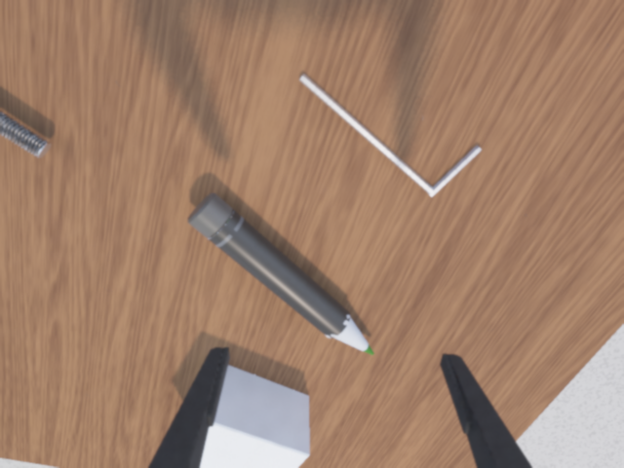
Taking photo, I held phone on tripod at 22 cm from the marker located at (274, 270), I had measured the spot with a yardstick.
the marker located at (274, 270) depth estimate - 22 cm
